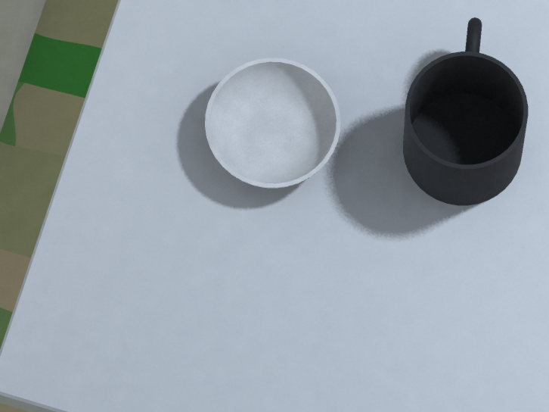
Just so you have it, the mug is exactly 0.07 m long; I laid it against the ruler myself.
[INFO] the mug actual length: 0.07 m
